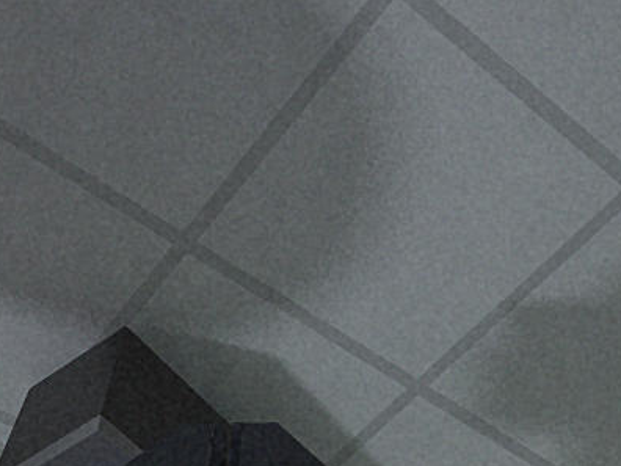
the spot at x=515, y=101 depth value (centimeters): 11.7
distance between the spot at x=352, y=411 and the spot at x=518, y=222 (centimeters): 5.1
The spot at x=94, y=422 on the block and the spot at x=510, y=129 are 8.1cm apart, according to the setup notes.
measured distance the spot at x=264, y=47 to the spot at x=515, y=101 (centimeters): 4.1
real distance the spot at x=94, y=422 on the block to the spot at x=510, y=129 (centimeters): 8.1
